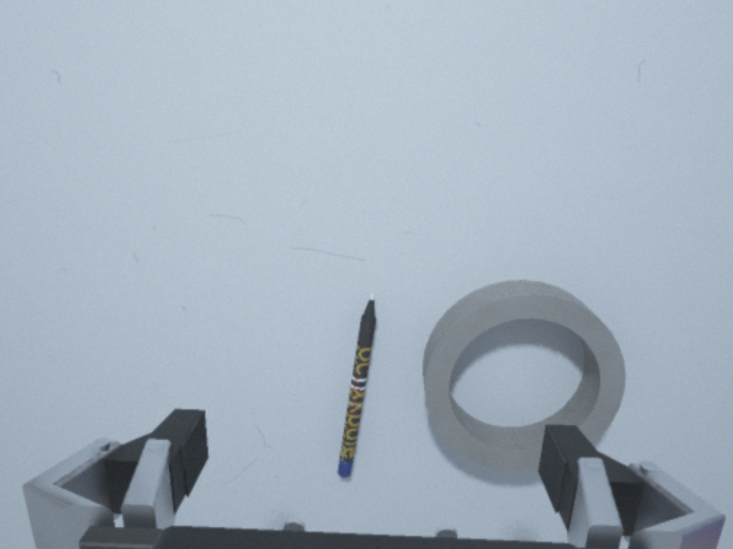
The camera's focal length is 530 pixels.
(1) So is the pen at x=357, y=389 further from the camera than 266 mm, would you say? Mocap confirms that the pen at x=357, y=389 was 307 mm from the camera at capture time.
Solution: yes
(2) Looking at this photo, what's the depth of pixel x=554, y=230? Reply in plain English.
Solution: Pixel x=554, y=230 is at a depth of 284 mm.
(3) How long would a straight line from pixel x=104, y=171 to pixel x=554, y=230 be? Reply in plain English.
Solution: A string stretched from pixel x=104, y=171 to pixel x=554, y=230 would measure 241 mm.
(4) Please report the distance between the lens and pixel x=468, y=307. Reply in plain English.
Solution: In camera coordinates, pixel x=468, y=307 has a depth of 280 mm.
